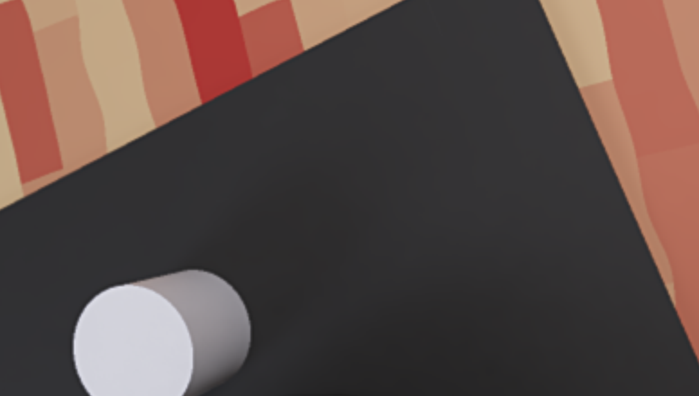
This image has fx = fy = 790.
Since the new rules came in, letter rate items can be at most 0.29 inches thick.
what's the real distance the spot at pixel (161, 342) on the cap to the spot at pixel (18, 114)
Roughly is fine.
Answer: about 3 inches
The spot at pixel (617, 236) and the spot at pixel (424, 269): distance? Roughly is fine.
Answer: about 2 inches
